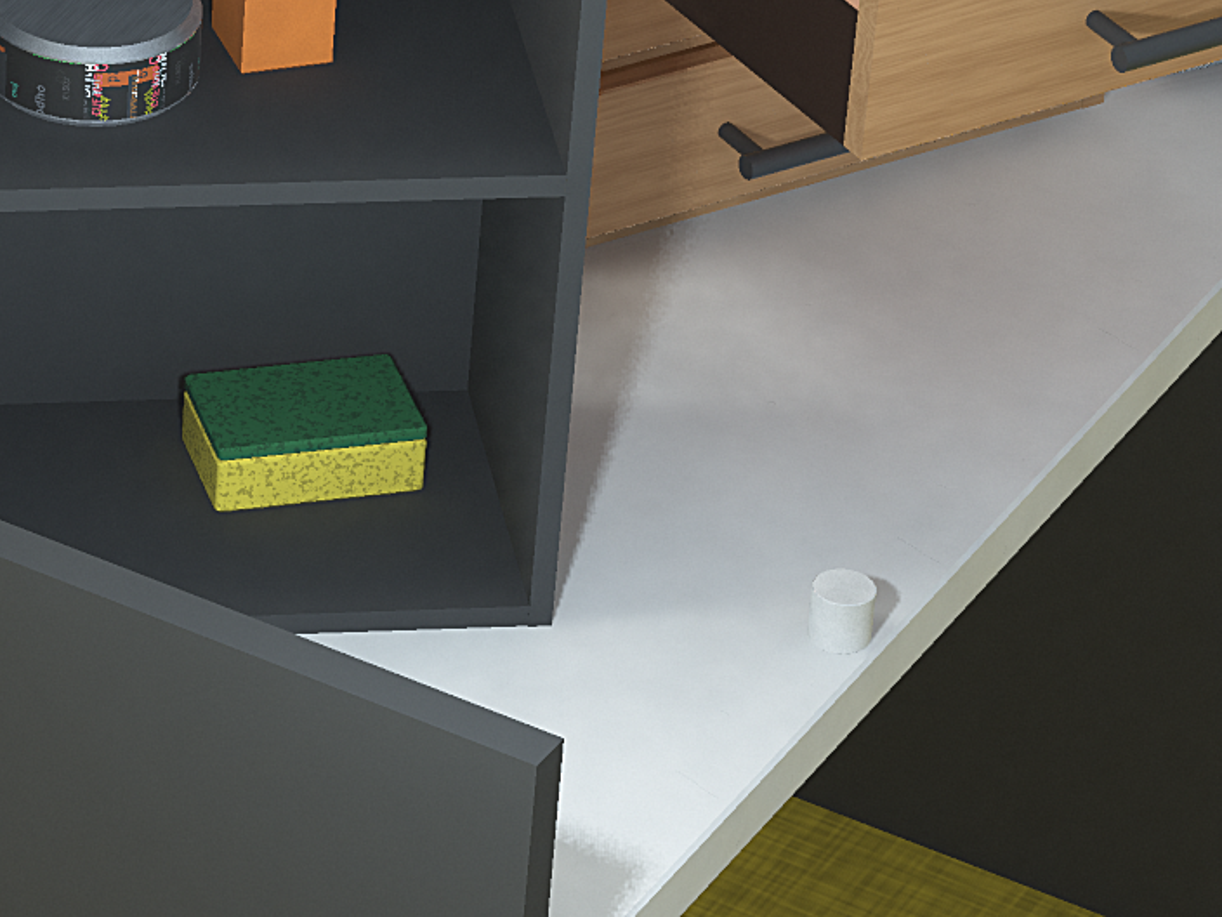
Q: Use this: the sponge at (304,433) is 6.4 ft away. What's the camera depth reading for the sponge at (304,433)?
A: 6.4 ft.
